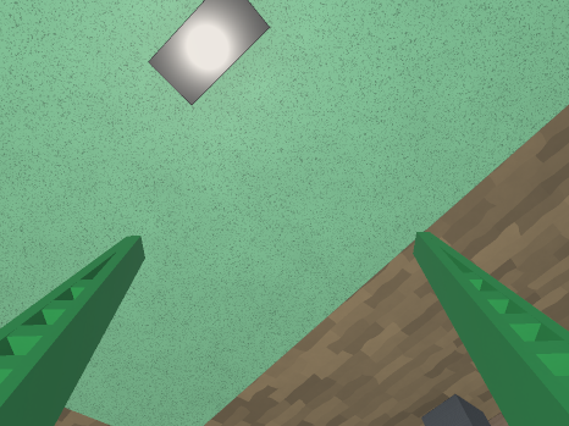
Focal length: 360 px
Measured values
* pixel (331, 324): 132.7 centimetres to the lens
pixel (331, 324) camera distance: 132.7 centimetres
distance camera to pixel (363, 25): 32.2 centimetres
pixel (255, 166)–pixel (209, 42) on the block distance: 12.5 centimetres
